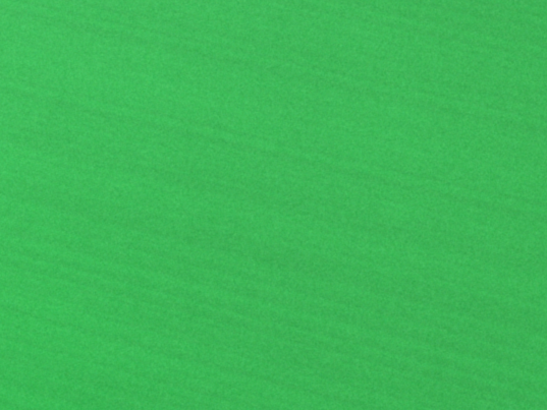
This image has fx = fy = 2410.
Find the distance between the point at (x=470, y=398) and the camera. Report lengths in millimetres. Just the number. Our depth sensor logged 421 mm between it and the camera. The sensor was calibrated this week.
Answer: 421
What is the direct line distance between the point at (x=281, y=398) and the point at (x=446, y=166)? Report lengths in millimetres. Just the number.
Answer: 61
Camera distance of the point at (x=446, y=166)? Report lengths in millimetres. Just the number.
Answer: 402
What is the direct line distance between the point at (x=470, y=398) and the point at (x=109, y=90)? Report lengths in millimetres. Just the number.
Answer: 83
